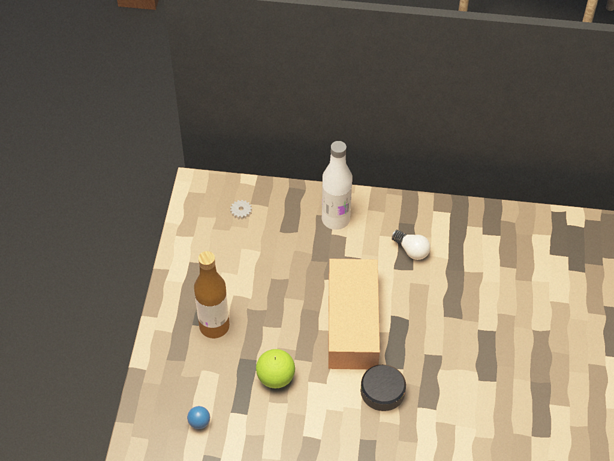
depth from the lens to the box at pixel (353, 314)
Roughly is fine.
2.2 m.

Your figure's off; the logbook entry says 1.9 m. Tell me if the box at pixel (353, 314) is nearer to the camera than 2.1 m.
Yes.

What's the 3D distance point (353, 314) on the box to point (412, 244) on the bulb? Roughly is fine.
0.2 m.

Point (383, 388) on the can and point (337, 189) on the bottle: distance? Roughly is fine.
0.4 m.

